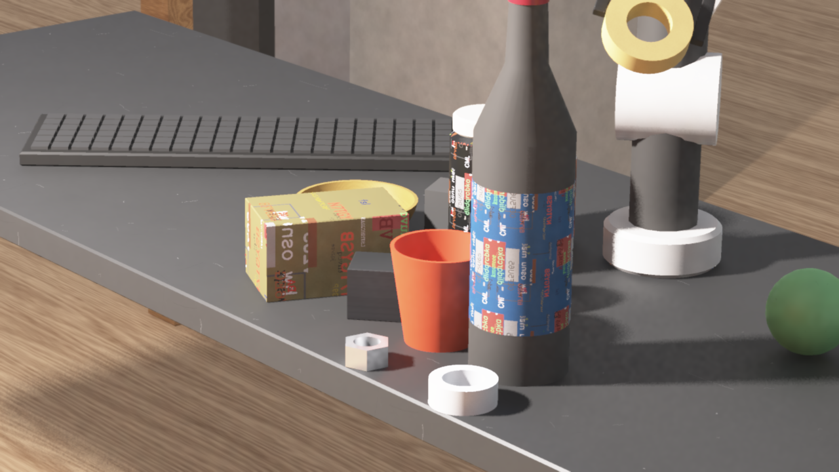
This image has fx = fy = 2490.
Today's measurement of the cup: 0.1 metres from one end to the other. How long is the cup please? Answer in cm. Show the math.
Actual size ≈ 10.0 cm, as given
There's nothing to calculate: the length is 10.0 cm.
